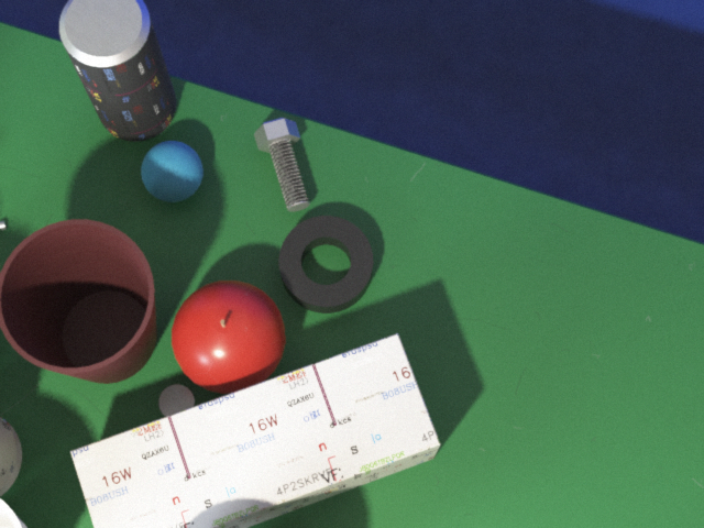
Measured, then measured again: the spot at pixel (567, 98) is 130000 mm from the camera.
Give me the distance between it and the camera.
130000 mm can't be right. It looks like about 1548 mm.

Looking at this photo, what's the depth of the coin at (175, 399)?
871 mm

